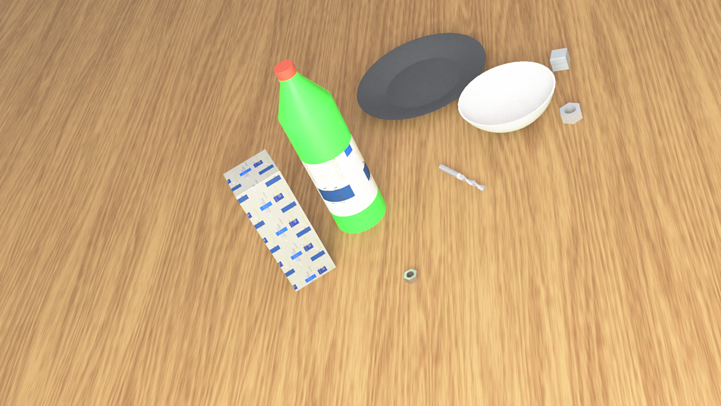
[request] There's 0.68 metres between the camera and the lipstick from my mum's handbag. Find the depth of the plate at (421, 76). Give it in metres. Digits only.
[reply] 1.76
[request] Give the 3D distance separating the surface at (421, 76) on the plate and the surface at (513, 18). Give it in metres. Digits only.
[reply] 0.21
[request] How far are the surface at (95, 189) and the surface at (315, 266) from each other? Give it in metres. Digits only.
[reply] 0.68
